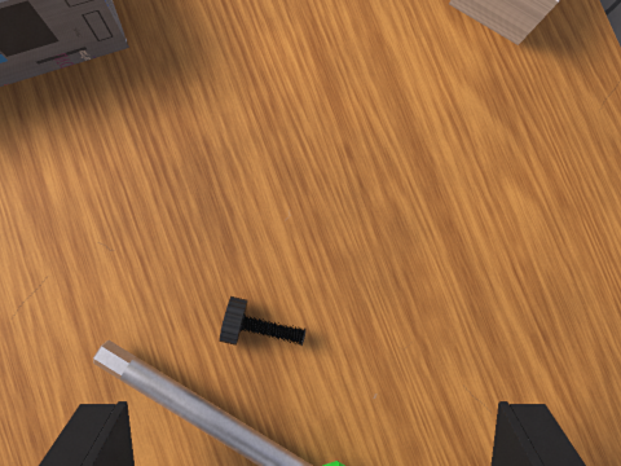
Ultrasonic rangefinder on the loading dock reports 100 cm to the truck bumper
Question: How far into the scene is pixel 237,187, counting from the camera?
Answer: 18.7 cm.

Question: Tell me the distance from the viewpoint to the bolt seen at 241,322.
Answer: 16.9 cm.

